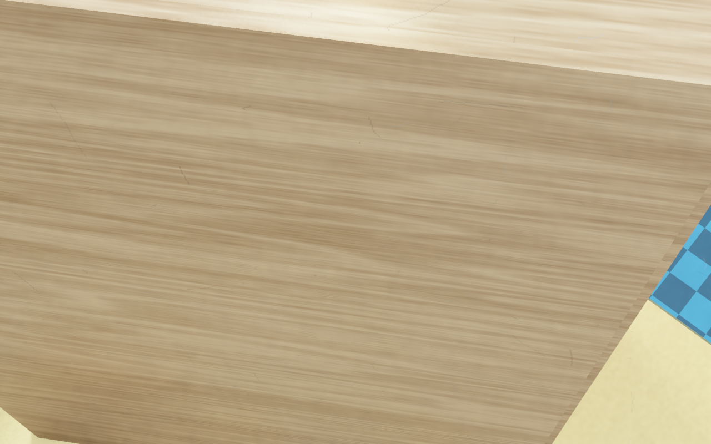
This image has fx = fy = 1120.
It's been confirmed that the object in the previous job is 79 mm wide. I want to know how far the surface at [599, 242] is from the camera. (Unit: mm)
Relative to the camera, the surface at [599, 242] sits at a depth of 267 mm.

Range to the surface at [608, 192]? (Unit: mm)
Along the camera's viewing axis, the surface at [608, 192] is 243 mm out.

